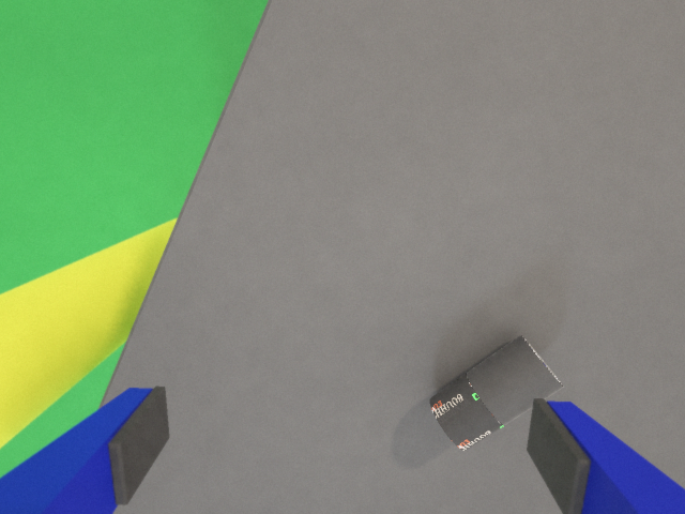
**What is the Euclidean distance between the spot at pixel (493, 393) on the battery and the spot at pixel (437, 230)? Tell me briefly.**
2.8 inches

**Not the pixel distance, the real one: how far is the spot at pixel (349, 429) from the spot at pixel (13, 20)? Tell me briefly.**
Around 43.1 inches.

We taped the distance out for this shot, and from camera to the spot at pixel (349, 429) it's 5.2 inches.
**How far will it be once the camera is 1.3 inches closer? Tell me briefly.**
That would be 3.9 inches.

